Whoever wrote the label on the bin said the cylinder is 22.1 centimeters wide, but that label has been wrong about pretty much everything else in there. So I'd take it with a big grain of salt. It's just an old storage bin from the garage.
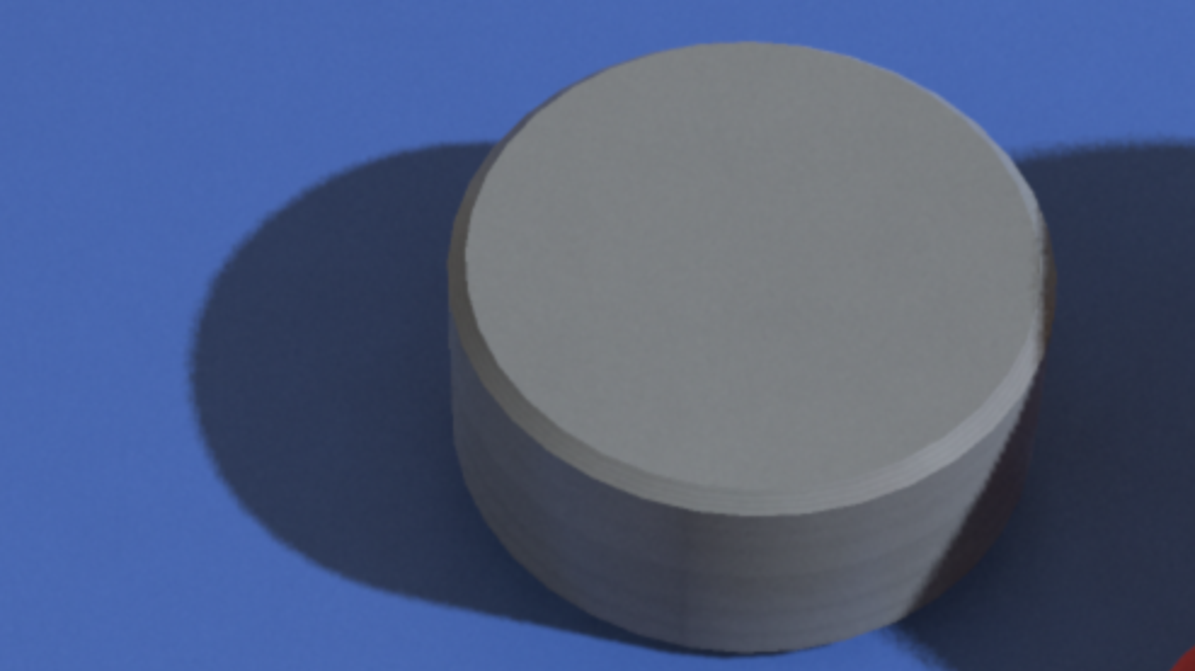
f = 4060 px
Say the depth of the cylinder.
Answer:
32.4 centimeters
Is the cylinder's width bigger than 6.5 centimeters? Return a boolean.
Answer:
False
